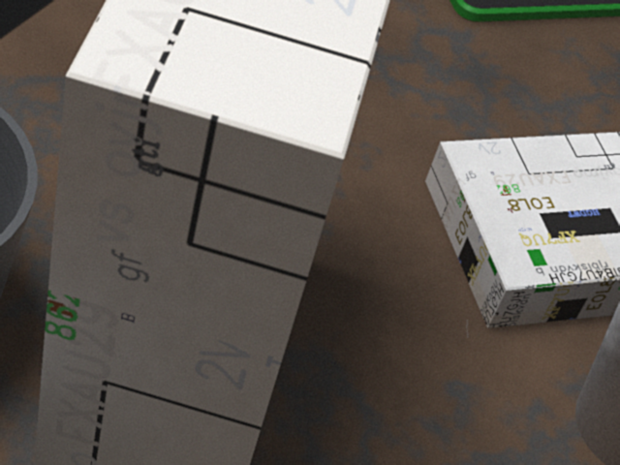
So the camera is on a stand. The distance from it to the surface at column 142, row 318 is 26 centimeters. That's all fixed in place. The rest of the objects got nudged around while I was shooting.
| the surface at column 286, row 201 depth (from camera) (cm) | 22.8 |
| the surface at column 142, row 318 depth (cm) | 26 |
